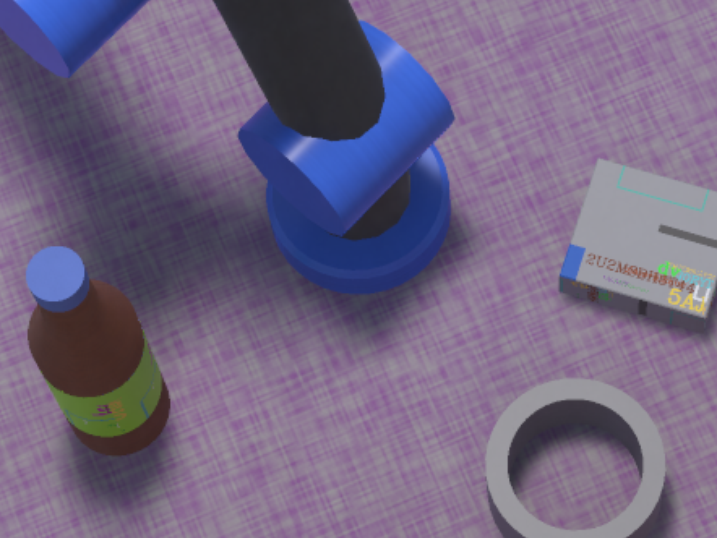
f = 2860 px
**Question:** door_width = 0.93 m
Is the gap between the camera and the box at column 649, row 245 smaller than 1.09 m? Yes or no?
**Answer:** No

